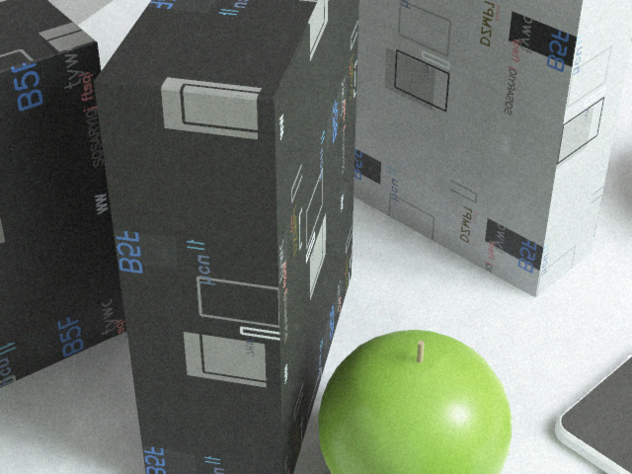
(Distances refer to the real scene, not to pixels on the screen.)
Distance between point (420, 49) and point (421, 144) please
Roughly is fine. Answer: 6 centimeters
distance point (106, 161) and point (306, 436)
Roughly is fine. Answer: 19 centimeters
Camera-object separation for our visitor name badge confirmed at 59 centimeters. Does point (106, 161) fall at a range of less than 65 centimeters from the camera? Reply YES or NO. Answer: YES
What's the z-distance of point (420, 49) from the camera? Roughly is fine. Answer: 60 centimeters
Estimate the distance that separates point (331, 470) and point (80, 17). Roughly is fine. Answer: 200 centimeters
